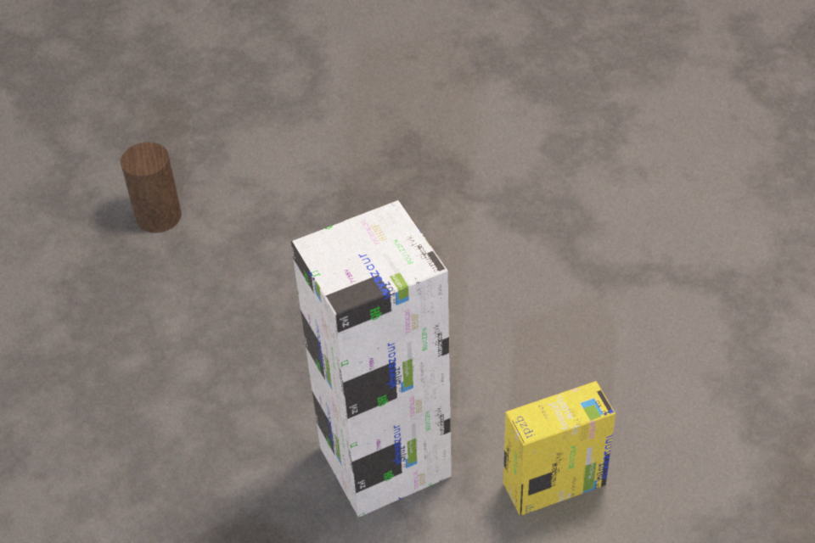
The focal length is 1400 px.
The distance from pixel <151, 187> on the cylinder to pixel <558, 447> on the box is 40.6 centimetres.
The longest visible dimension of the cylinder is 7.6 centimetres.
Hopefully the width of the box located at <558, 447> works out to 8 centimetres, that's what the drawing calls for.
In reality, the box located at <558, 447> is 8.2 centimetres wide.
